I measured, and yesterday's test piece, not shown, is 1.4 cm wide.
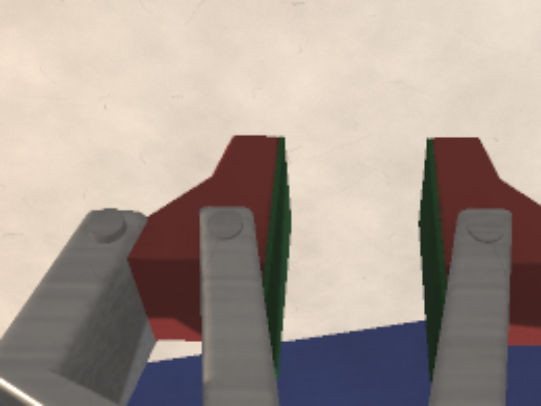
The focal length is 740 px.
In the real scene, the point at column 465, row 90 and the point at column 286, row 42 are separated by 8.9 cm, point to point.
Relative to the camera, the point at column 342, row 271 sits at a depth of 46.8 cm.
